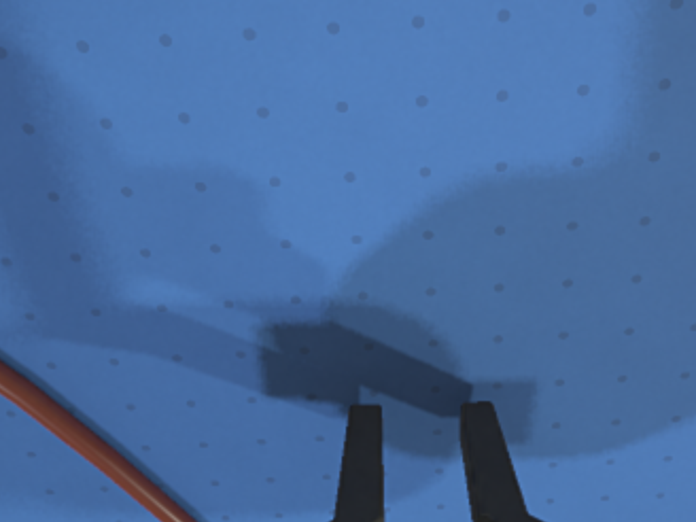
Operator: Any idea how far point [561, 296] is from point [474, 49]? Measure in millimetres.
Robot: 49
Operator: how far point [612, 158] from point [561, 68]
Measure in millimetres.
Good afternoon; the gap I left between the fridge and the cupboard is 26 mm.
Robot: 18
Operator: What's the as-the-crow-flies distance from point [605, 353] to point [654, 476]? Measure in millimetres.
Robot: 39
